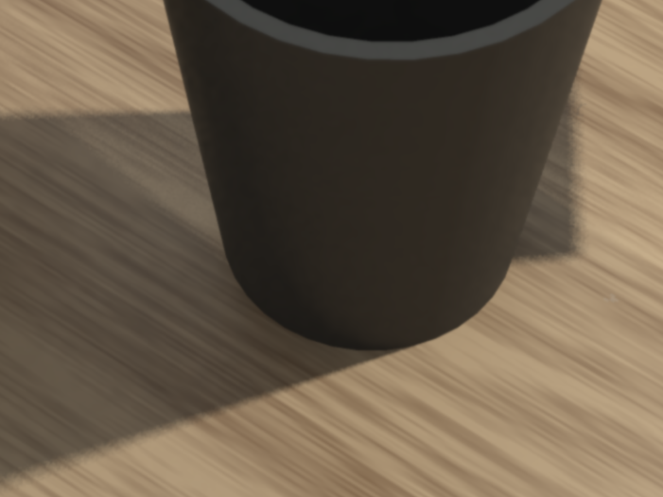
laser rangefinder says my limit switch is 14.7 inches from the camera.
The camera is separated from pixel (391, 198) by 15.7 inches.
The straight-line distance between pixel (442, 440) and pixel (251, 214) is 2 inches.
